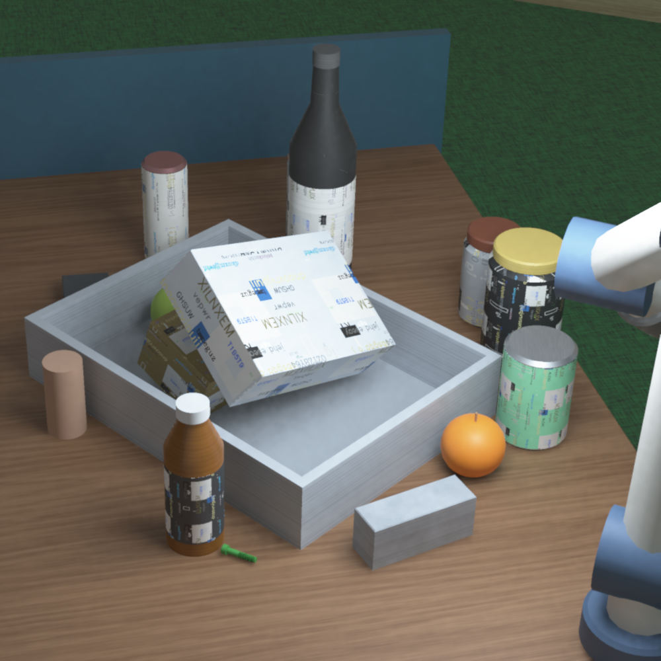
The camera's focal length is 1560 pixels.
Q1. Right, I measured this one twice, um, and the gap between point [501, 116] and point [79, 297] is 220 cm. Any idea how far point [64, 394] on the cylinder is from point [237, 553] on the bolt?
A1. 25 cm

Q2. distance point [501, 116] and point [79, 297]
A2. 220 cm

